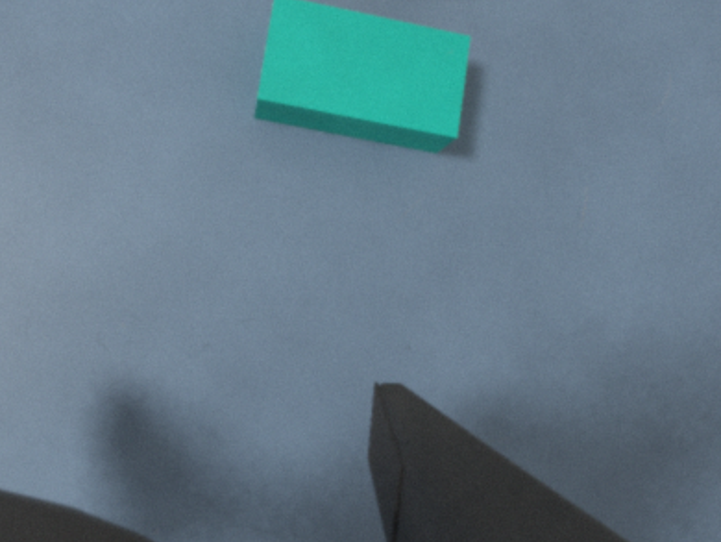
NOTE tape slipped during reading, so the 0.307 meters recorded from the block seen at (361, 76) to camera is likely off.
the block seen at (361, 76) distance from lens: 0.166 meters.
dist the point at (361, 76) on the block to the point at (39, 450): 0.141 meters.
